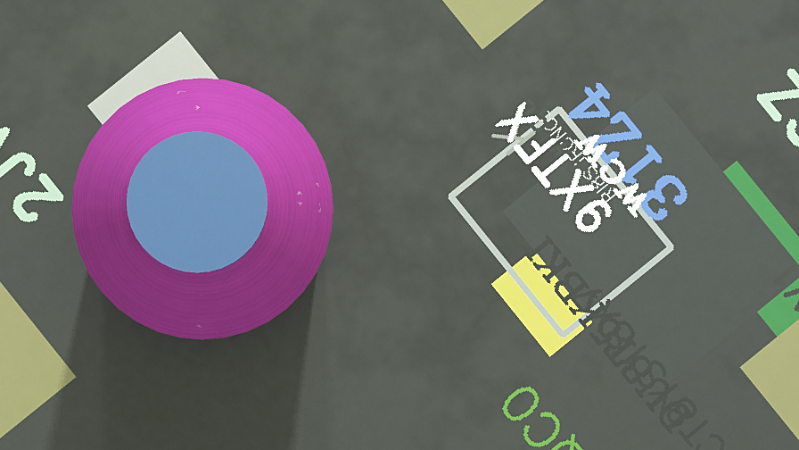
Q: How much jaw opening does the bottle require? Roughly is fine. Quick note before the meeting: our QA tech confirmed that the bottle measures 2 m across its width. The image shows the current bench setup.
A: That 2 m doesn't fit this picture. I'd estimate 2 in.
